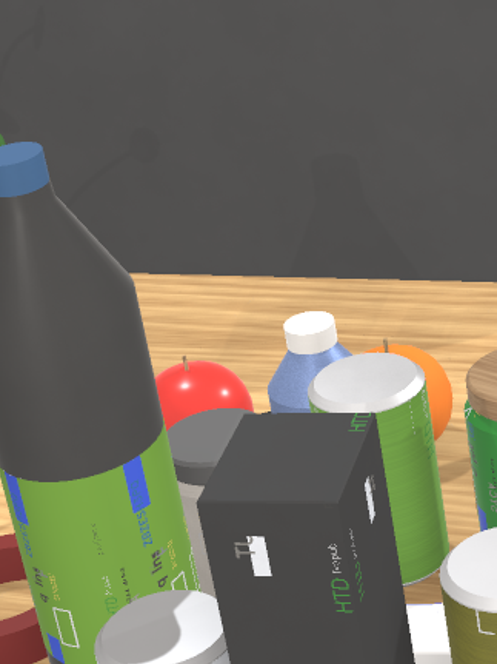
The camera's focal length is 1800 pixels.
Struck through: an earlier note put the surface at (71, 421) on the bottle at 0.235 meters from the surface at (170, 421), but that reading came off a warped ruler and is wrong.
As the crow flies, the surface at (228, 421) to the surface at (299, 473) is 0.279 meters.
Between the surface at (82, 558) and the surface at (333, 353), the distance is 0.221 meters.
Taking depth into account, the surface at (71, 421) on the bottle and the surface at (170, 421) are 0.273 meters apart.
